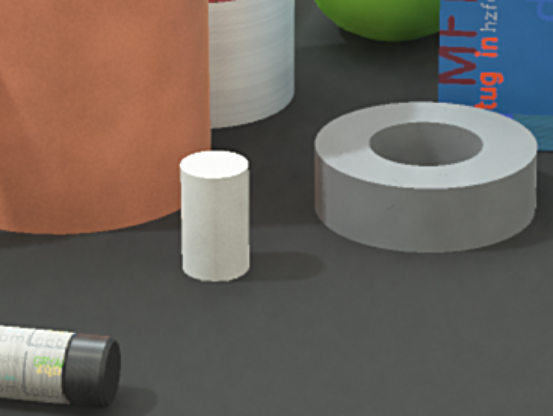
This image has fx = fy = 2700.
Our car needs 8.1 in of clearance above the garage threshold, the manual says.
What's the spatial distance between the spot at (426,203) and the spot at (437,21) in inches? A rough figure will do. Approximately 6 in.
